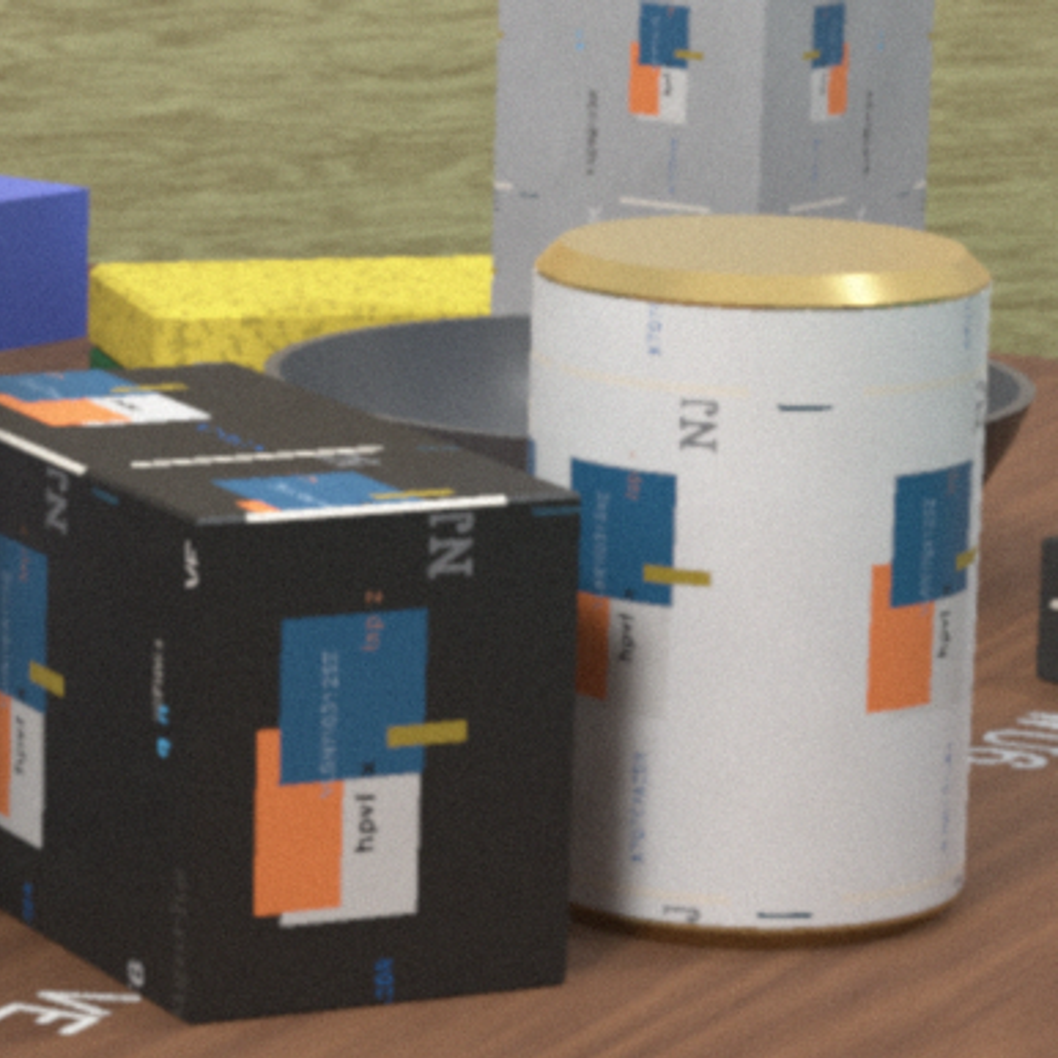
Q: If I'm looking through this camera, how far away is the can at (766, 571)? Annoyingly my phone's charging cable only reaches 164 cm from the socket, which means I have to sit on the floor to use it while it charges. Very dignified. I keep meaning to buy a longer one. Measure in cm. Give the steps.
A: Actual size ≈ 6.5 cm
Edge pixels: (579, 577), (973, 589)
Size in pixels = √((973 - 579)² + (589 - 577)²) = 394 px
Focal length ≈ 6290 px
Depth = focal length × actual size / size in pixels = 6290 × 6.5 / 394 = 103.8 cm
